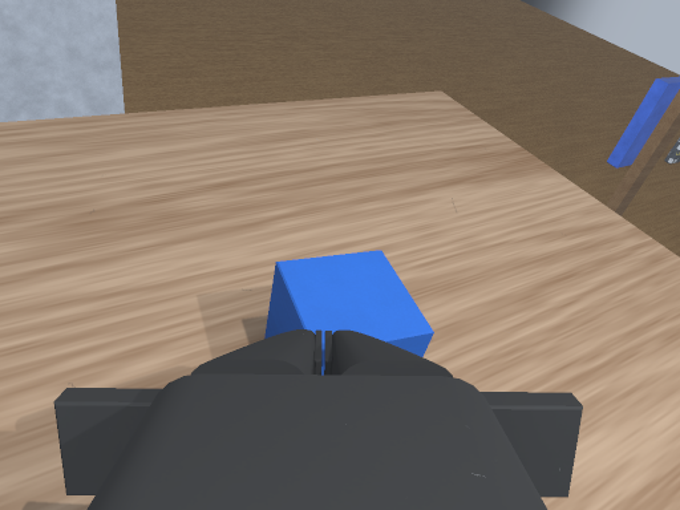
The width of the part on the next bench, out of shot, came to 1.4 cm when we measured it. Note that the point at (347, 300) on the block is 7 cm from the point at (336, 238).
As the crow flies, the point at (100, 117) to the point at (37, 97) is 124 cm.
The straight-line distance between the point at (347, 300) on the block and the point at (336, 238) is 7 cm.
